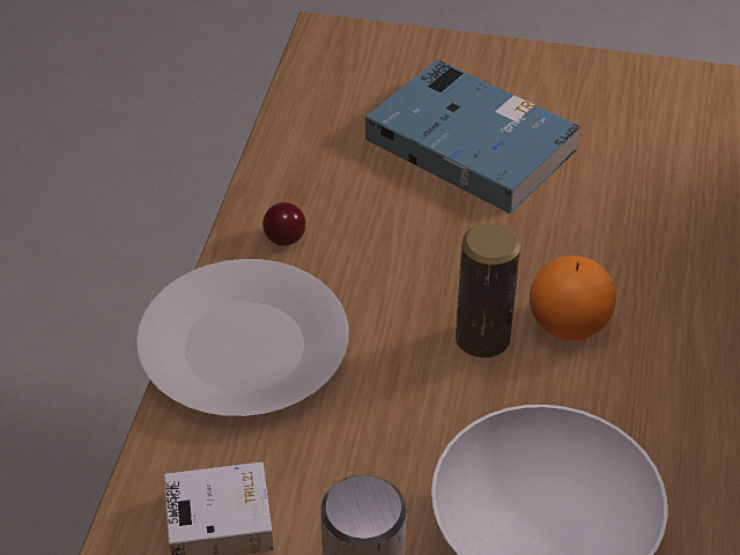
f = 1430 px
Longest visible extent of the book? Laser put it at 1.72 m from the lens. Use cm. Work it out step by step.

Distance from the camera = 172.0 cm (as stated)
Edges: (393, 93), (551, 173)
Apparent span = √((551 − 393)² + (173 − 93)²) = 177 px
Actual span = distance from the camera × apparent span ÷ focal length = 172.0 × 177 ÷ 1430 = 21.3 cm
